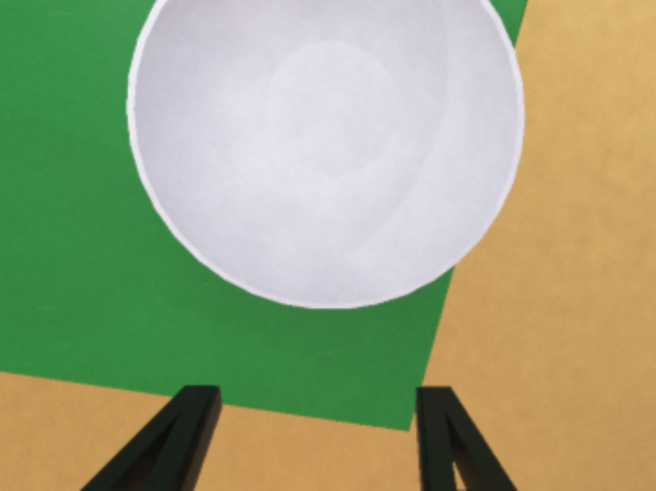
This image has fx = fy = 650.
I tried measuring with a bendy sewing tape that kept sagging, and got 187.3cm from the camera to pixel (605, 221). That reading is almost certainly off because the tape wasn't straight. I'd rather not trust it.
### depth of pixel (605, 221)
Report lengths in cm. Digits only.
137.6

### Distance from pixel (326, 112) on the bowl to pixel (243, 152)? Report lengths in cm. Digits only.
5.1

